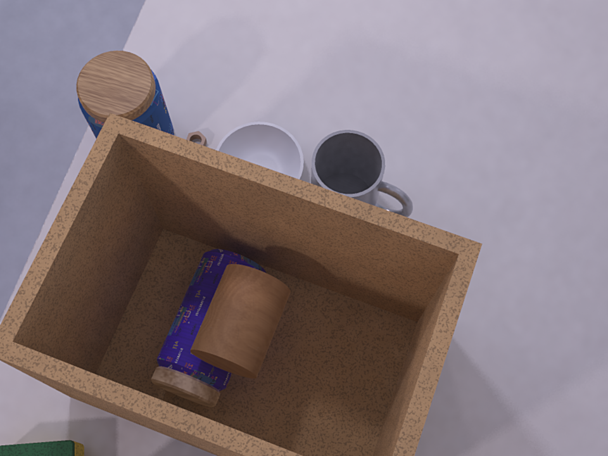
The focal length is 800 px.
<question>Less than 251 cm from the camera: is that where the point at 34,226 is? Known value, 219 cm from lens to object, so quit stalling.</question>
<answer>Yes.</answer>
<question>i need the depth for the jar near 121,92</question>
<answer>96 cm.</answer>
